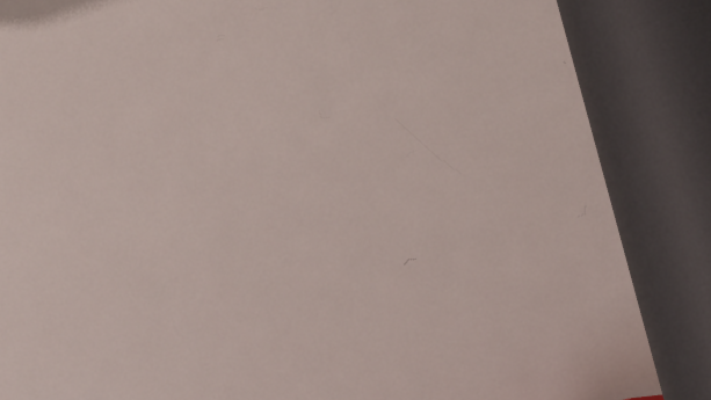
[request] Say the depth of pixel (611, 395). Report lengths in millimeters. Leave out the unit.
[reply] 1124
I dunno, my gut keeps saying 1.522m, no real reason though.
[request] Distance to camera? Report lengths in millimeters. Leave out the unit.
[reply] 1124
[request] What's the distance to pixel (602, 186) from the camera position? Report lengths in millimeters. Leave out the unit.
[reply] 1130
